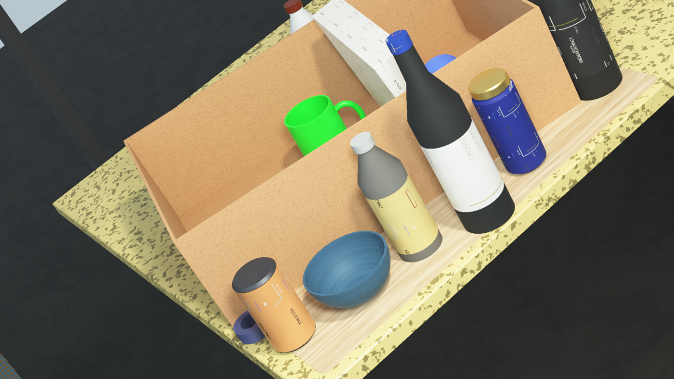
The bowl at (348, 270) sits 5.6 ft from the camera.
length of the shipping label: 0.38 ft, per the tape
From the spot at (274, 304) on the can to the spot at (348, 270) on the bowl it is 0.5 ft.
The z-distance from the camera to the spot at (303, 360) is 5.3 ft.
